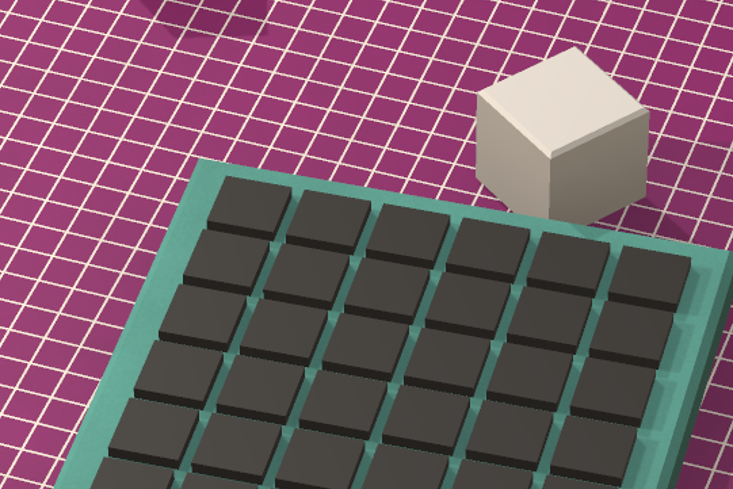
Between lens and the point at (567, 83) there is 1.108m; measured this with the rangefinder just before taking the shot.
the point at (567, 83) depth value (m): 1.108
